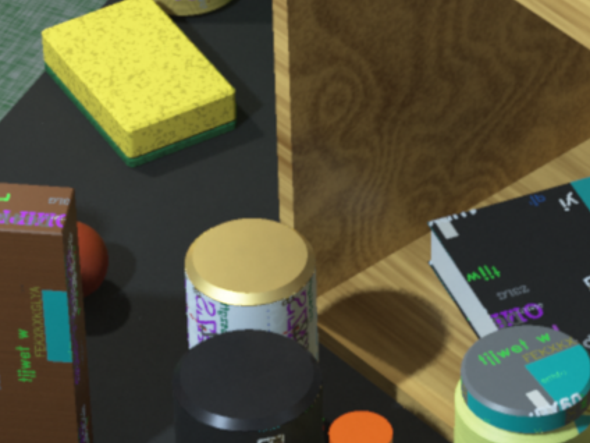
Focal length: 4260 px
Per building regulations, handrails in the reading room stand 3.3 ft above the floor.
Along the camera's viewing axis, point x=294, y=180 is 7.3 ft out.
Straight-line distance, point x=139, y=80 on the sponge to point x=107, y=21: 0.2 ft.
